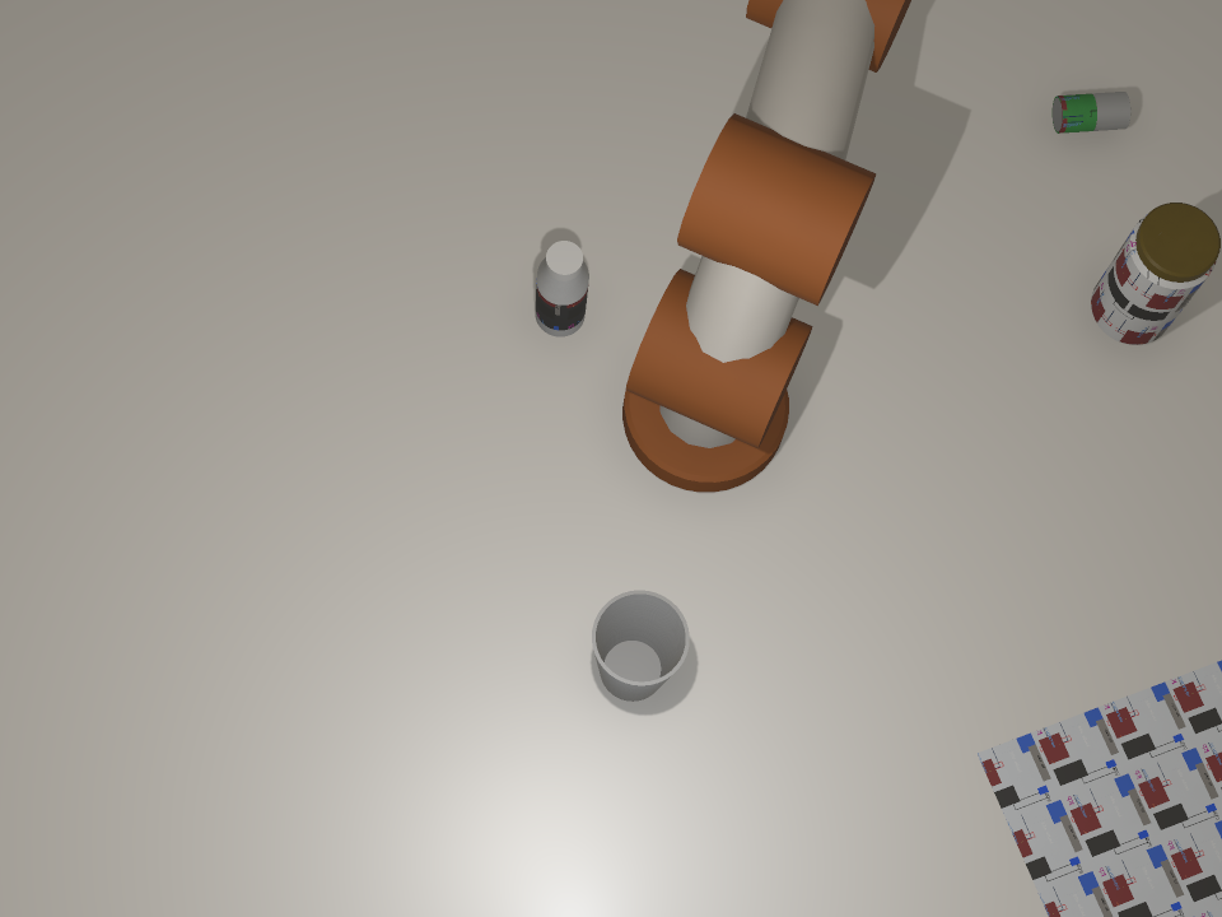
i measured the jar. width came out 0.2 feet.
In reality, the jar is 0.2 feet wide.
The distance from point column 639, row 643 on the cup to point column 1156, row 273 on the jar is 1.5 feet.
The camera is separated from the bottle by 5.3 feet.
